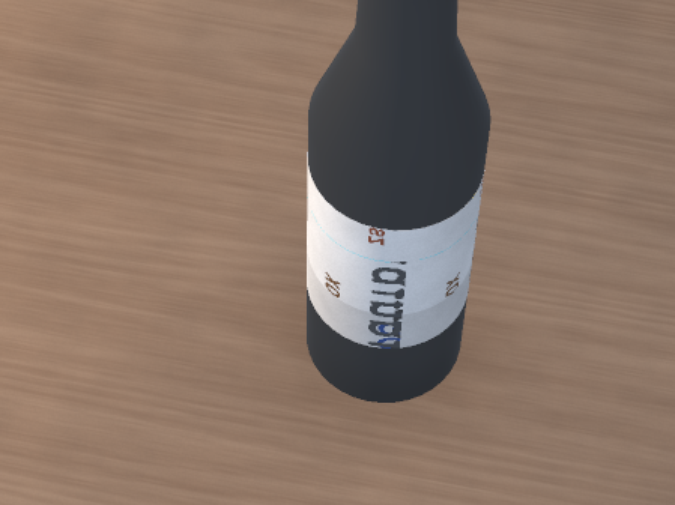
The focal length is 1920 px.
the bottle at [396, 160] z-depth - 0.606 meters
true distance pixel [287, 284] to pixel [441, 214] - 0.139 meters
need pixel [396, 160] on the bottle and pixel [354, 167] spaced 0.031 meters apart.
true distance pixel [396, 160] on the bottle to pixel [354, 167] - 0.015 meters
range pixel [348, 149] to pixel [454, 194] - 0.04 meters
